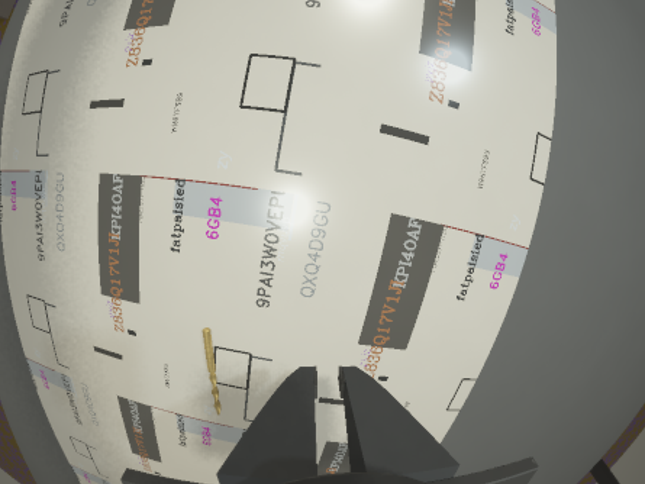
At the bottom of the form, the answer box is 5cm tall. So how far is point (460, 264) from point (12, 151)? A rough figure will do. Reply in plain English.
The distance from point (460, 264) to point (12, 151) is 33cm.

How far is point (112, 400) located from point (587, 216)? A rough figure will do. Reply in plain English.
The vector from point (112, 400) to point (587, 216) has a length of 41cm.

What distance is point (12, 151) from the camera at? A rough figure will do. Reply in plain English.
Measured from the camera, point (12, 151) is 14cm away.

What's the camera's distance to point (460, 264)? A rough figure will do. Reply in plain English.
The camera is separated from point (460, 264) by 18cm.

